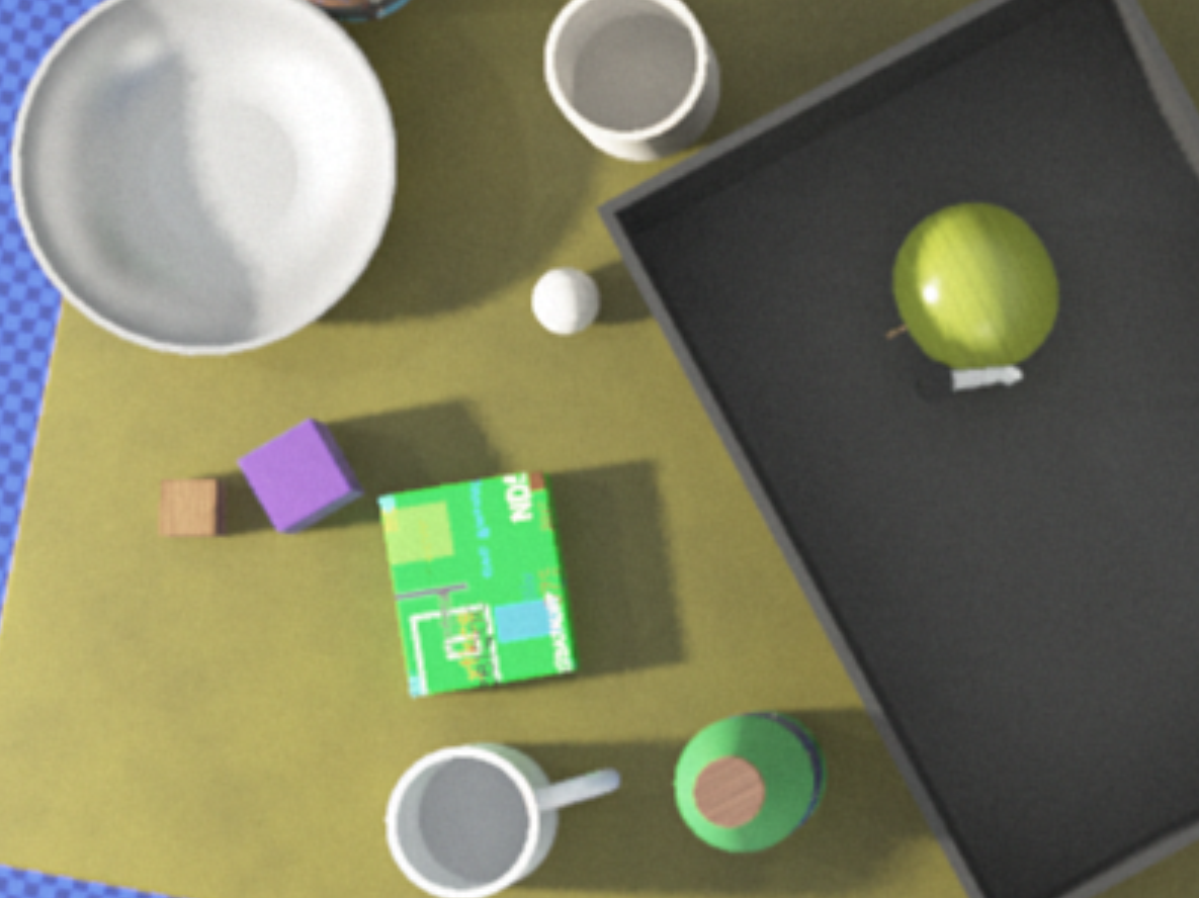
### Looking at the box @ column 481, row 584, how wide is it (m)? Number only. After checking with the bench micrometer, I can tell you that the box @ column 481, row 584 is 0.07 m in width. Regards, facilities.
0.07

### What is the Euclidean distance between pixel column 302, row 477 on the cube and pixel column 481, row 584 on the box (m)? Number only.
0.09

